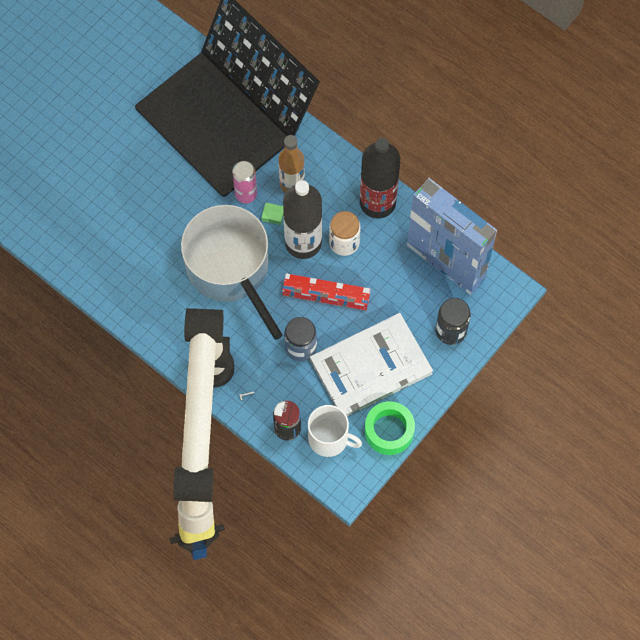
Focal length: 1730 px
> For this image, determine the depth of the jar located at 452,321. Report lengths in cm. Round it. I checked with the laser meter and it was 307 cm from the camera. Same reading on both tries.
307
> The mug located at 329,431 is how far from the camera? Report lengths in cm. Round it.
310
